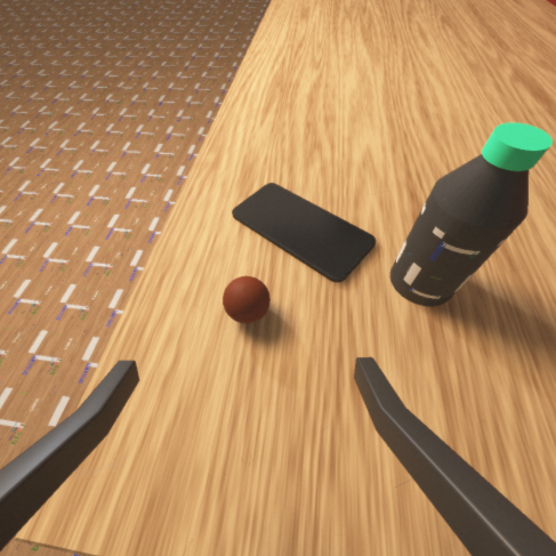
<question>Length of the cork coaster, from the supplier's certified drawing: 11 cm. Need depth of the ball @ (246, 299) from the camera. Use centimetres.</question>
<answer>23.9</answer>
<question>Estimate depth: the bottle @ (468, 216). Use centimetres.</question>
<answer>19.6</answer>
